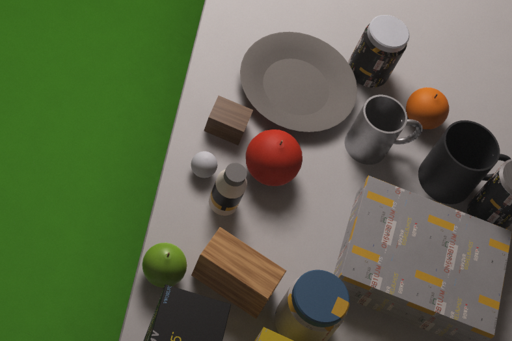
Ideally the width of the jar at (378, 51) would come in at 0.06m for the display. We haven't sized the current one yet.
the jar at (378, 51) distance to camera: 1.55m
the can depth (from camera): 1.42m
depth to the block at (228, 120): 1.49m
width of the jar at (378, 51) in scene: 0.07m
